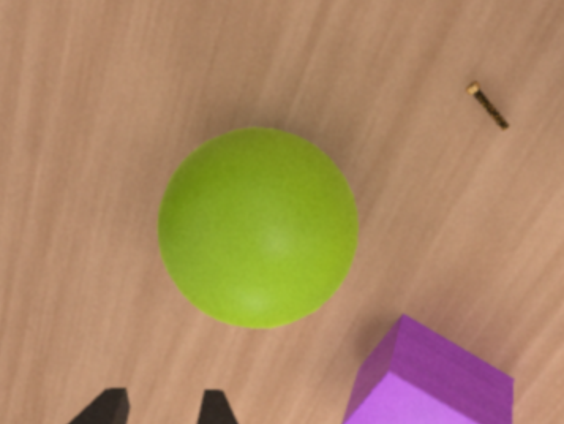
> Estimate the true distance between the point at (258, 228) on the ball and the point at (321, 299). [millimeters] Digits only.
36
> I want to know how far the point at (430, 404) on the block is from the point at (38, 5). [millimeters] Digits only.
200
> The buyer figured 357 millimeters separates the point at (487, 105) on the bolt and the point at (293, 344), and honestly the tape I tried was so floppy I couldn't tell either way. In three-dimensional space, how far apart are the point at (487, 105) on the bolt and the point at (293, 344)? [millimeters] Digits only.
135
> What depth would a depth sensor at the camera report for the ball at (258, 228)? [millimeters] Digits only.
206
